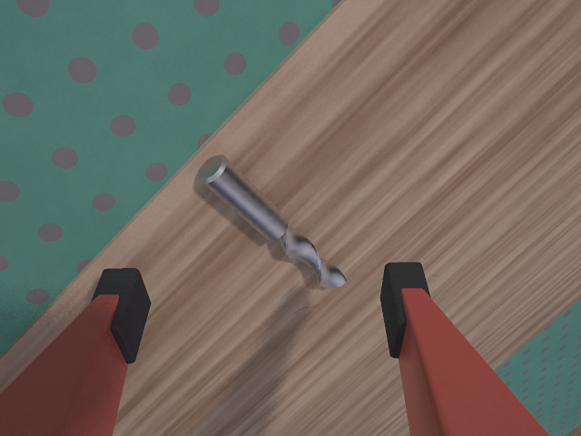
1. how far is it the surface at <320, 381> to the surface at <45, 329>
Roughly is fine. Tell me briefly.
Roughly 12 cm in a straight line.
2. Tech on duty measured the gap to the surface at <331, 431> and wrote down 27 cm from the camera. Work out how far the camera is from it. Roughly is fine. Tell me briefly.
27 cm.
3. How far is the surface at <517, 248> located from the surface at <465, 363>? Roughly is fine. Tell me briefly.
I get 16 cm.
